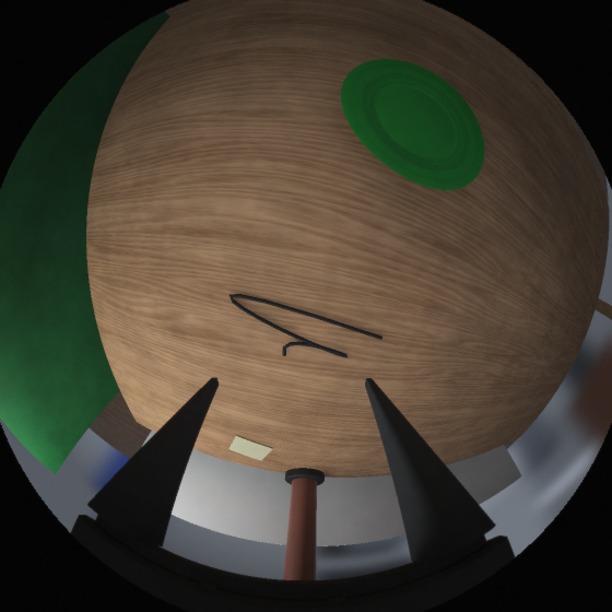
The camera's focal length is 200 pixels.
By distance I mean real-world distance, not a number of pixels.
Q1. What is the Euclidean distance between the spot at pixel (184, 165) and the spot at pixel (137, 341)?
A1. 25.7 cm

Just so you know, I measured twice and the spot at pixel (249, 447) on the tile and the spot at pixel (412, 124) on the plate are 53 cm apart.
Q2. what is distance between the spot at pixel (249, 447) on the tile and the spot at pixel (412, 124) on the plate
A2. 53 cm

